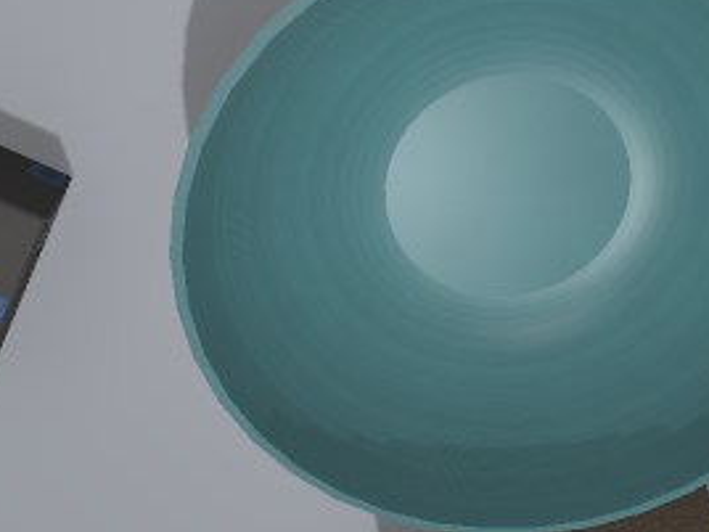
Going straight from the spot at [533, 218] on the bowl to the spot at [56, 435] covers 17.2 cm.
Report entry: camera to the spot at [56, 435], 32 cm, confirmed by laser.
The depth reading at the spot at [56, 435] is 32 cm.
